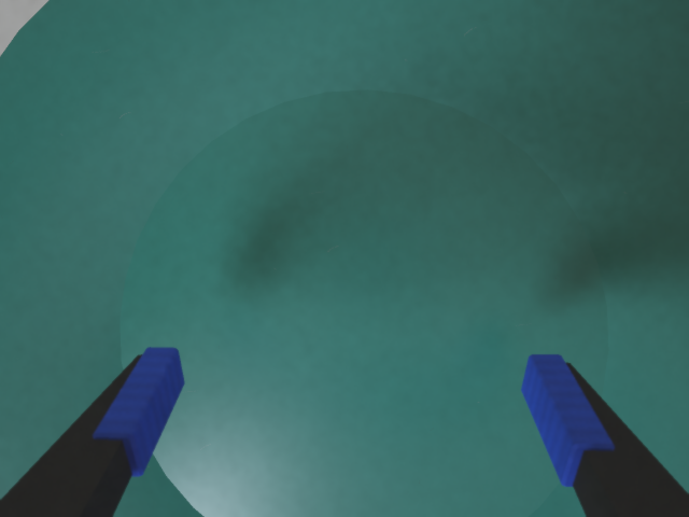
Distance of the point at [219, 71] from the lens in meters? 0.124
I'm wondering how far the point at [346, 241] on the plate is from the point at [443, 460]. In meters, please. 0.062
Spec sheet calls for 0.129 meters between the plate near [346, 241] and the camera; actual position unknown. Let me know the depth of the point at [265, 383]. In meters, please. 0.128
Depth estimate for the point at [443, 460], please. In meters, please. 0.125
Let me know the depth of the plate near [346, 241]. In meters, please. 0.126
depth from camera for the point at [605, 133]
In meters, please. 0.117
